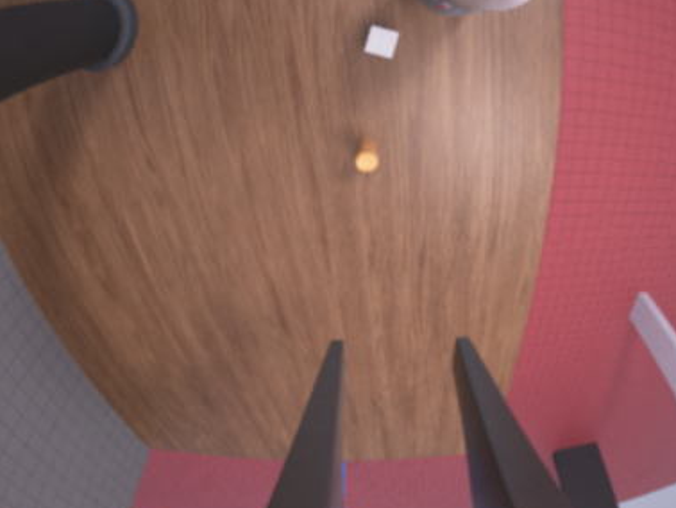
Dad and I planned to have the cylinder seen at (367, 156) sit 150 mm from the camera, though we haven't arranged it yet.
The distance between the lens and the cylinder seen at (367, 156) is 330 mm.
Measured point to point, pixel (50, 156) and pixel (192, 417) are 540 mm apart.
